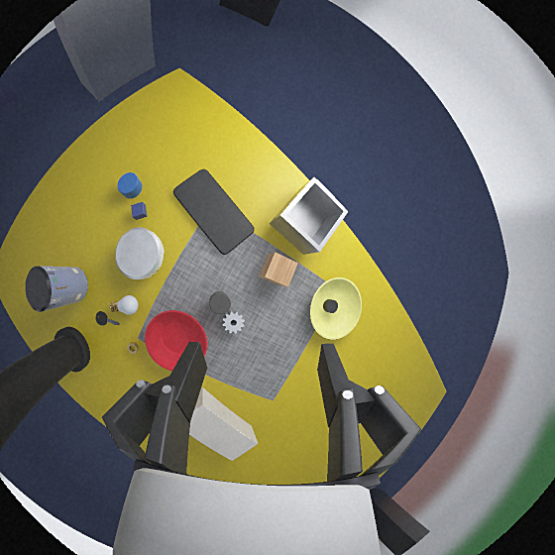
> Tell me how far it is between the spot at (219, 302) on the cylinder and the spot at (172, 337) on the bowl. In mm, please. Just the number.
113
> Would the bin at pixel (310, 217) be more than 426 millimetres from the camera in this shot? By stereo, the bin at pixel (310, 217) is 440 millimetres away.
yes
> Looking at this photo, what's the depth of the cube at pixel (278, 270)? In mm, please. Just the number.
373
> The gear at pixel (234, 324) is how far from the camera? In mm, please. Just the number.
384
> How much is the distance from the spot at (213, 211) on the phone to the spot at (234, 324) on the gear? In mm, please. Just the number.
214
